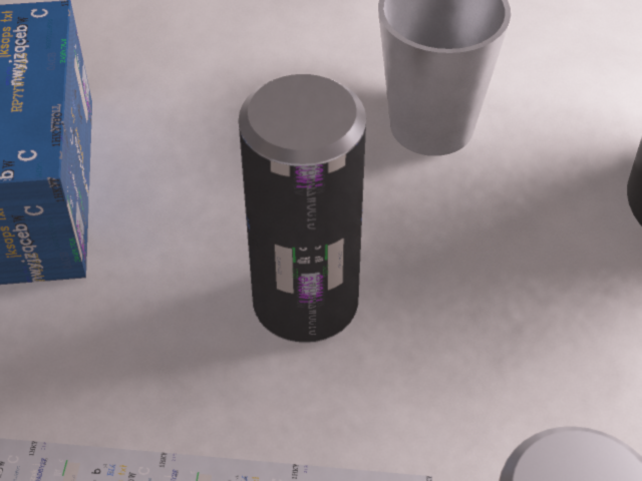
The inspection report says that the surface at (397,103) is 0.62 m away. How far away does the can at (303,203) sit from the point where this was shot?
About 0.48 m.
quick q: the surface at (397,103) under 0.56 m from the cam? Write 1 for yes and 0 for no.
0
